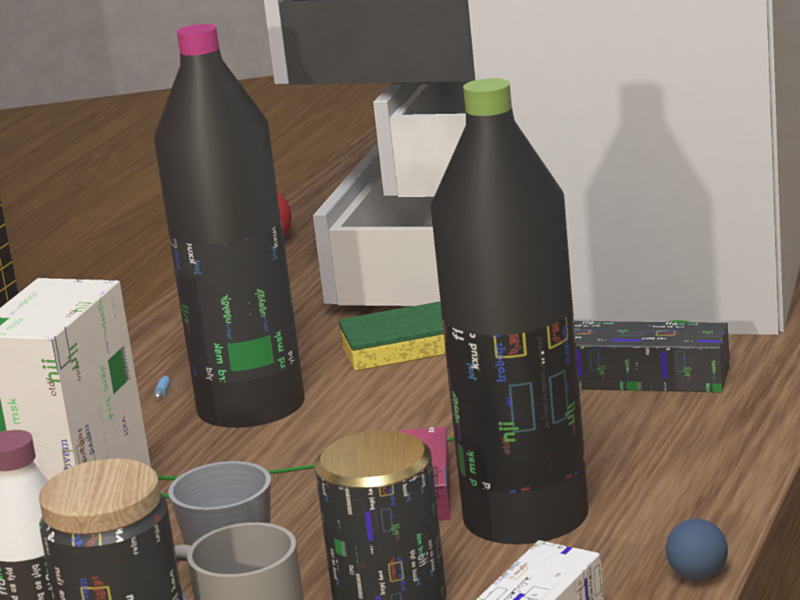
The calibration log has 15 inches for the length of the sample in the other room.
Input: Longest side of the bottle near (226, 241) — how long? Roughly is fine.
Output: 12 inches
